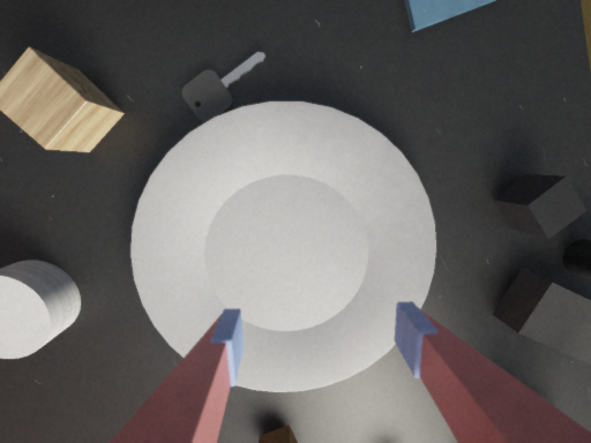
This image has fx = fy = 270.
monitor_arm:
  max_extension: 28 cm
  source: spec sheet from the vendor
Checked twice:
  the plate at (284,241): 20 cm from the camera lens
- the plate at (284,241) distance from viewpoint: 20 cm
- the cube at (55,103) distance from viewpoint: 14.4 cm
